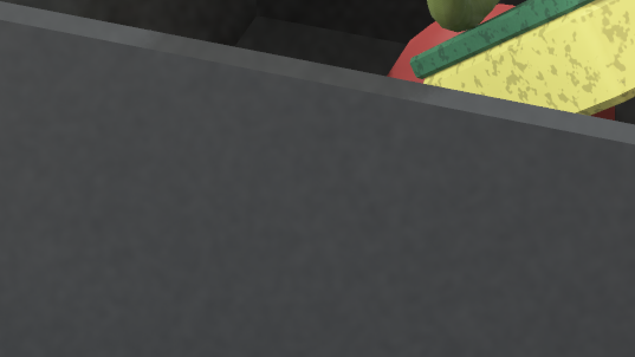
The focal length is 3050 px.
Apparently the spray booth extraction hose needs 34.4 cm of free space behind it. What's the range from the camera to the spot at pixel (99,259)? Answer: 73.1 cm
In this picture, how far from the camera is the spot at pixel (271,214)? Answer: 70.5 cm
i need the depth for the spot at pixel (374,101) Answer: 67.6 cm
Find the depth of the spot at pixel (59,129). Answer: 71.3 cm
